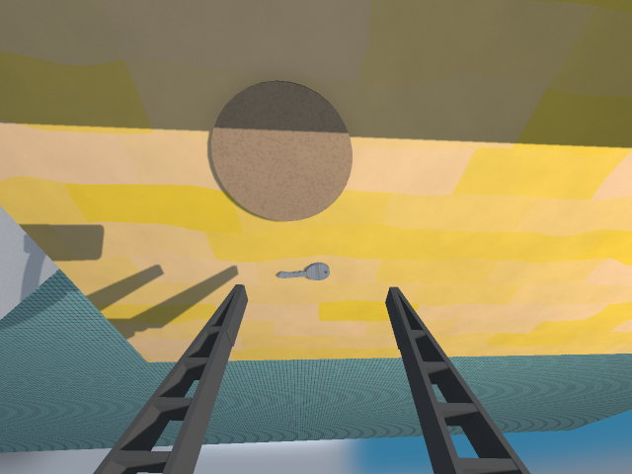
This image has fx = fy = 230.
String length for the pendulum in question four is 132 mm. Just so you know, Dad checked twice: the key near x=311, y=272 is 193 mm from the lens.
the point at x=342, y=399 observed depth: 2085 mm.
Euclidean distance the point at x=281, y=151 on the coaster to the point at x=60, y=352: 2082 mm.
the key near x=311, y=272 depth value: 193 mm.
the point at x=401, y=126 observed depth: 127 mm.
